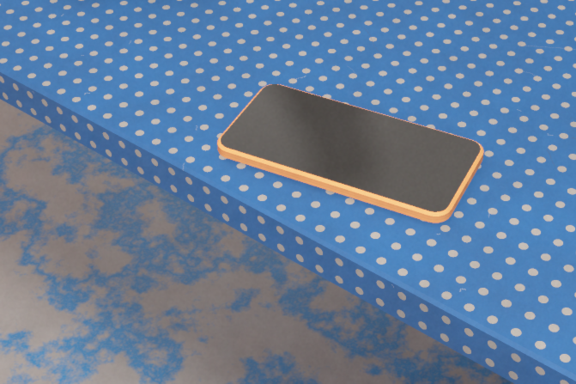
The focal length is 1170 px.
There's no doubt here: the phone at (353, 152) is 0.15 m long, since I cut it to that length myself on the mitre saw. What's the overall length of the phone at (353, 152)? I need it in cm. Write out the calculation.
True size ≈ 15.0 cm (your figure)
Answer: 15.0 cm
